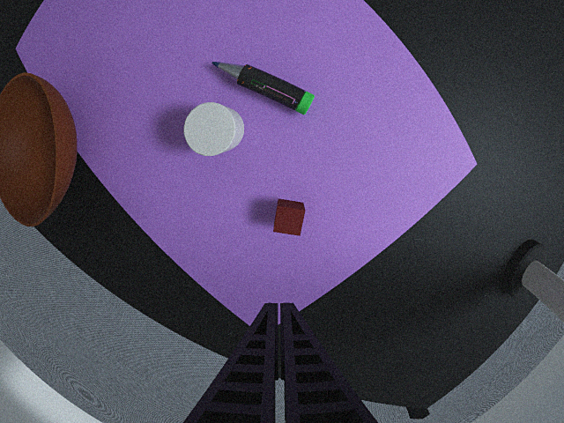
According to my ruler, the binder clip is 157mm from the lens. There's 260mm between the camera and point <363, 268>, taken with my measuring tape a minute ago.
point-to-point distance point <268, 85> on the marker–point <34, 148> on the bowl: 314mm
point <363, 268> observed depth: 260mm
